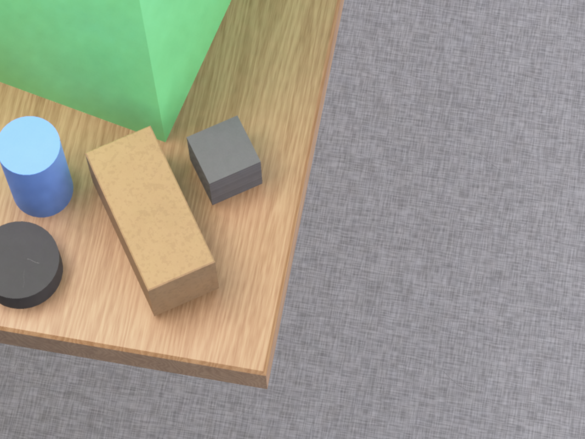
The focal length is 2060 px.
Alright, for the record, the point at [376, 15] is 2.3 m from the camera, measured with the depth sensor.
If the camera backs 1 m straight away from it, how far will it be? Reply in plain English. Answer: That comes to 3.3 m.
